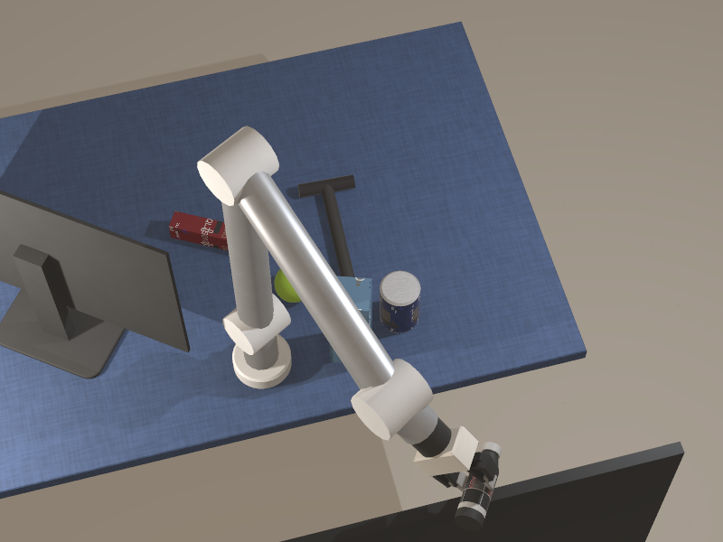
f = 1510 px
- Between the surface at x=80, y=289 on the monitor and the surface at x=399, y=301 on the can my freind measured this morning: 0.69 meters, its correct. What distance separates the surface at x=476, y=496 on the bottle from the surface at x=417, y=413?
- 0.22 meters.
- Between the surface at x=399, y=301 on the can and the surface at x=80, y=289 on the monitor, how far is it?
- 0.69 meters.
